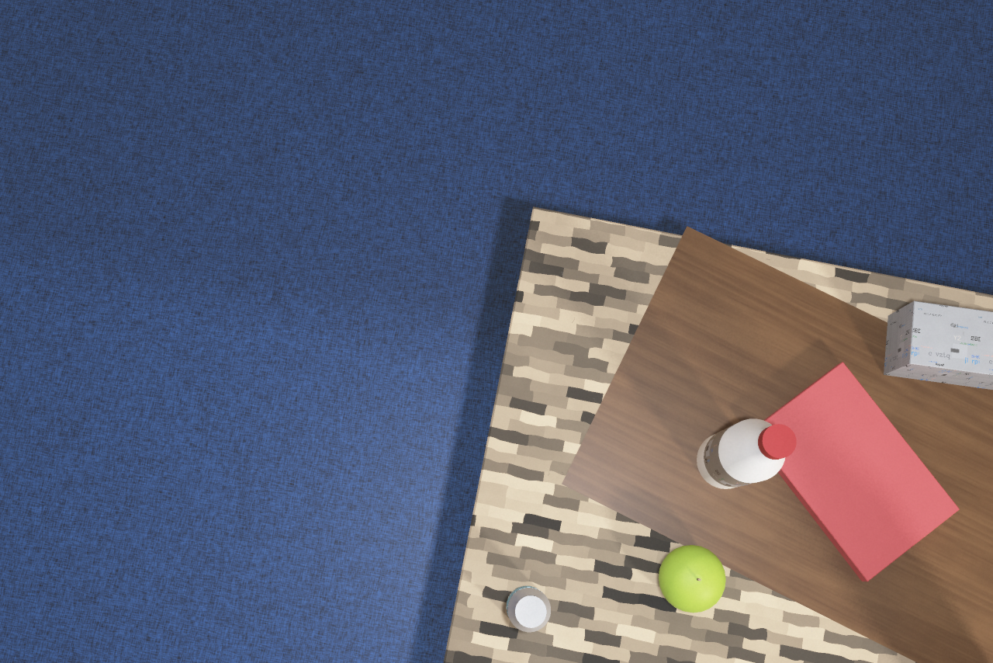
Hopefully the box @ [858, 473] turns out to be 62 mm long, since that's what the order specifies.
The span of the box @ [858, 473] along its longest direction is 195 mm.
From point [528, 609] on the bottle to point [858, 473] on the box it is 385 mm.
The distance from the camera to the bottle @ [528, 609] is 1108 mm.
